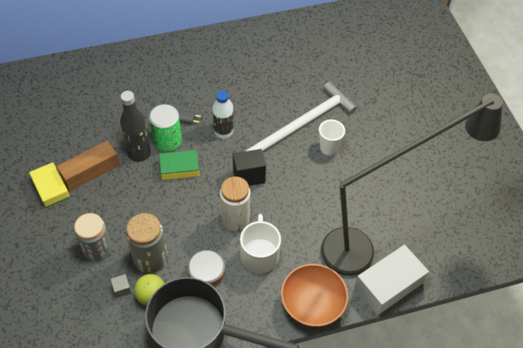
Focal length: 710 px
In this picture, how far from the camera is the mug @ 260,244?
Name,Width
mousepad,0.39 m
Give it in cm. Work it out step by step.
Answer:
True span ≈ 9.4 cm
Endpoints: (241, 243), (280, 243)
Span in the image = 280 - 241 = 39 px
Distance from the camera = focal length × true span / span in the image = 710 × 9.4 / 39 = 171.1 cm
